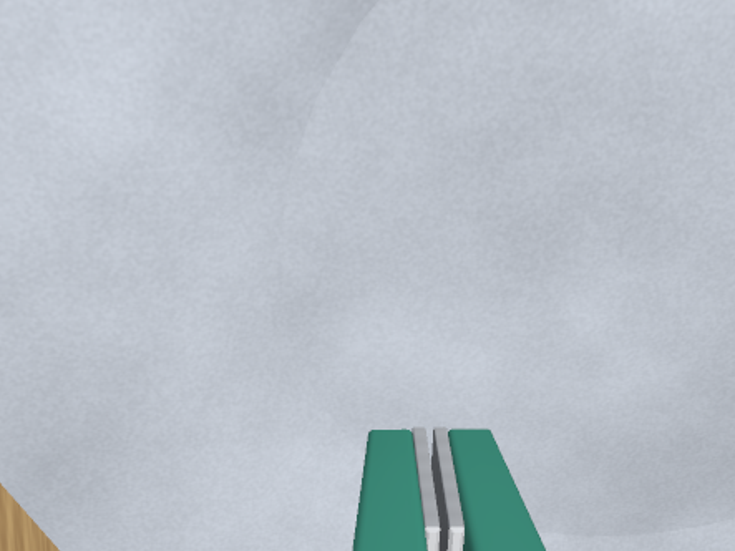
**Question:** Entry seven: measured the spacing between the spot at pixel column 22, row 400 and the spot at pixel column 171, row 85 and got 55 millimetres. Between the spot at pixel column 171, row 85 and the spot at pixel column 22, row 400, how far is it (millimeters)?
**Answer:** 55 millimetres, going by the figure you gave.

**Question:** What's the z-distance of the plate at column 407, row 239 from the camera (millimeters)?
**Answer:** The depth is 122 millimetres.

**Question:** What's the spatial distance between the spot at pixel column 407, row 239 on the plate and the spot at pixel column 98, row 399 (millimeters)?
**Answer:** I get 55 millimetres.

